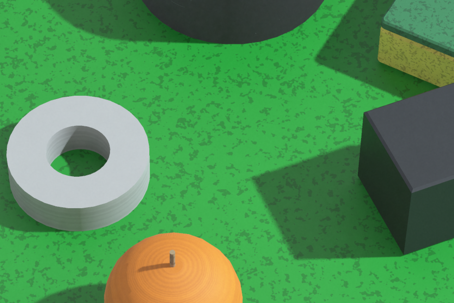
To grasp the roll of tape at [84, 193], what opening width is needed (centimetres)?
The roll of tape at [84, 193] measures 7 cm across.
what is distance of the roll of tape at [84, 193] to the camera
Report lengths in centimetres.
The roll of tape at [84, 193] is at a depth of 105 cm.
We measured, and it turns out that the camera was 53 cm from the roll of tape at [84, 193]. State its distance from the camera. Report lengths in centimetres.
The roll of tape at [84, 193] is at a depth of 53 cm.
